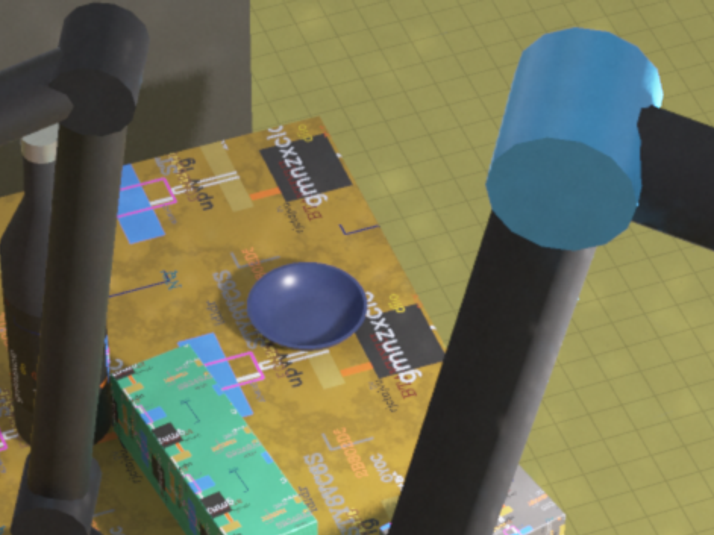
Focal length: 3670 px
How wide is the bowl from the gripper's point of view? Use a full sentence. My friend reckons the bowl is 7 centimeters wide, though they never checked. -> The span of the bowl from edge to edge is 9 centimeters.
